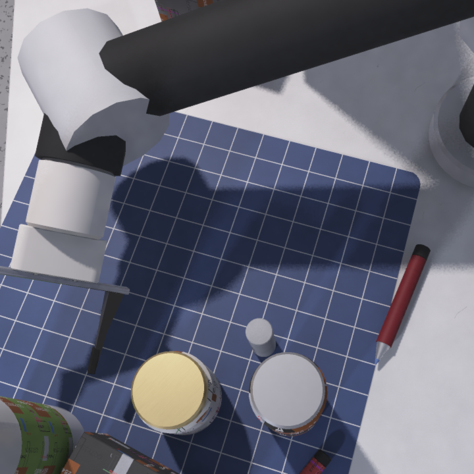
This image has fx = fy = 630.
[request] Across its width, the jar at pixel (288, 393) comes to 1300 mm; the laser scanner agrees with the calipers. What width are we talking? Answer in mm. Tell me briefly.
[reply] That 1300 mm doesn't fit this picture. I'd estimate 61 mm.
